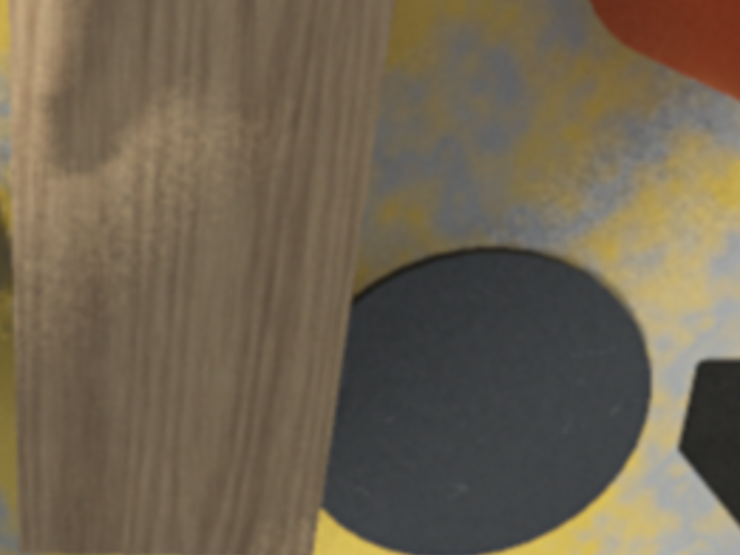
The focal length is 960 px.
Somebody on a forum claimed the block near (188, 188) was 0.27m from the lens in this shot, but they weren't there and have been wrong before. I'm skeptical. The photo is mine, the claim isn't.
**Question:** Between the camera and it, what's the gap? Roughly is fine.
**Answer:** 0.16m

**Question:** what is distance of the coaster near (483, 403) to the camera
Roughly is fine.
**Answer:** 0.25m

